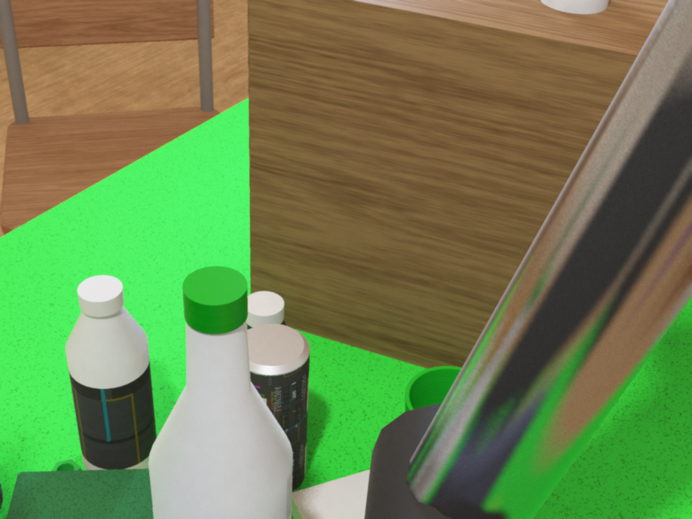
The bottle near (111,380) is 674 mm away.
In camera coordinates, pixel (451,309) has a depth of 812 mm.
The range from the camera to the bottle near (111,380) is 674 mm.
